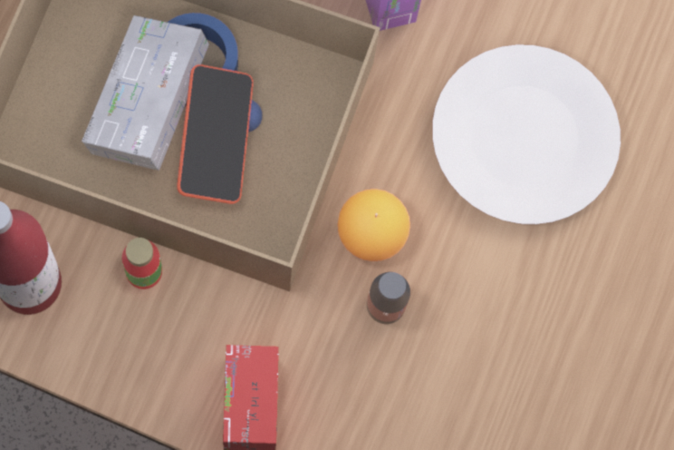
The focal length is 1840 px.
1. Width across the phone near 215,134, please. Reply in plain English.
Measured across, the phone near 215,134 comes to 0.08m.
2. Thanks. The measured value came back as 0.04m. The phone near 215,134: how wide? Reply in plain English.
The true width of the phone near 215,134 is 0.04m.
